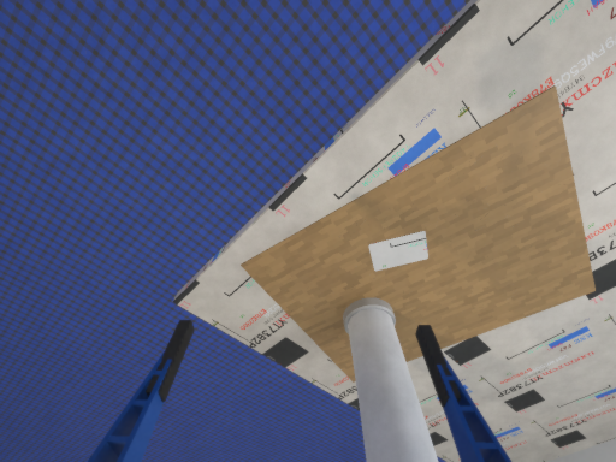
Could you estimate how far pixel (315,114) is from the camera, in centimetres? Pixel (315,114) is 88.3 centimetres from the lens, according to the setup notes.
88.3
